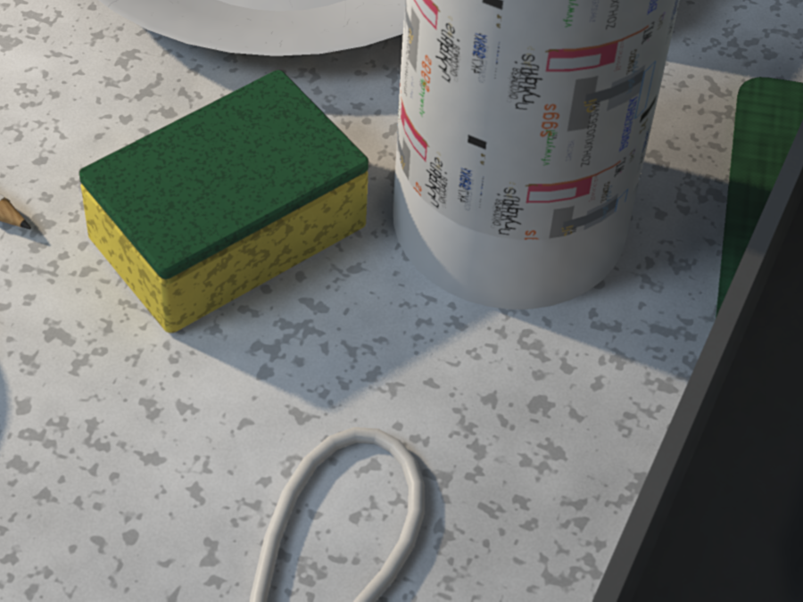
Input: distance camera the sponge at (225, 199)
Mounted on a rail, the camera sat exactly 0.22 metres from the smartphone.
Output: 0.628 metres
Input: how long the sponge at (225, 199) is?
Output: 0.097 metres
